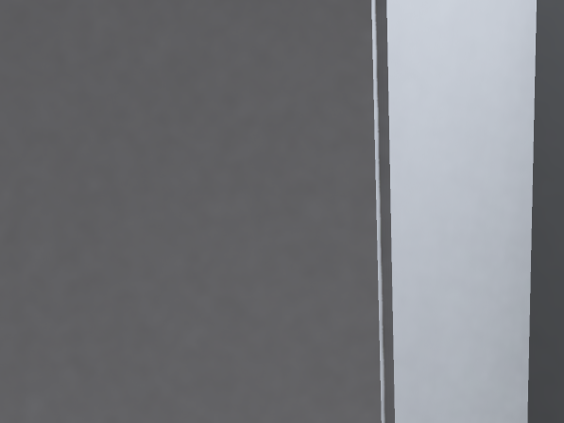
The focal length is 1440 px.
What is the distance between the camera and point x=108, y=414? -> 0.581 m
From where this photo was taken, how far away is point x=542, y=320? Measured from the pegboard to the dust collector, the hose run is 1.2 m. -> 0.926 m
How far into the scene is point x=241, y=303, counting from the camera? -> 0.539 m
